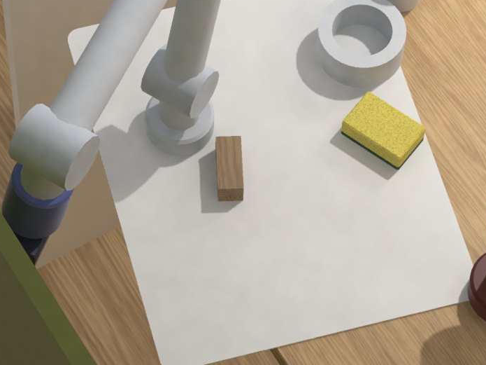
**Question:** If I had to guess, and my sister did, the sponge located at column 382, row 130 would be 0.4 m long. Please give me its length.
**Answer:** 0.1 m.

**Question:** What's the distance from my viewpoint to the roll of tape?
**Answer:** 3.1 m.

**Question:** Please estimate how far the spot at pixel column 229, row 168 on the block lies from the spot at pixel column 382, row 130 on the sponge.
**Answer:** 0.2 m.

